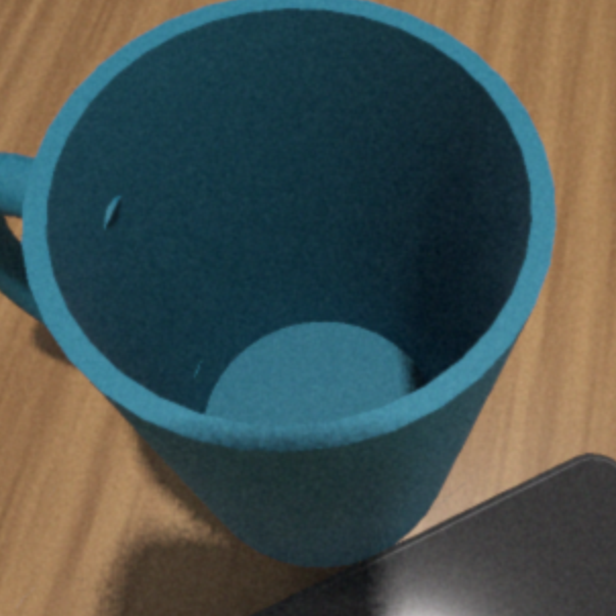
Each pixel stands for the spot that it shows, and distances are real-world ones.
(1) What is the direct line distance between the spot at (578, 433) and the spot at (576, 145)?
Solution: 0.091 m
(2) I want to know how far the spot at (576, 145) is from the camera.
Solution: 0.234 m
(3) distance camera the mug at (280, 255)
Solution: 0.175 m
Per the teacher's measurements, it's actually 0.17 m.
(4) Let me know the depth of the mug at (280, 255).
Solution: 0.17 m
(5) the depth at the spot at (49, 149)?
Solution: 0.101 m
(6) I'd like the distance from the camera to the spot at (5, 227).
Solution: 0.143 m
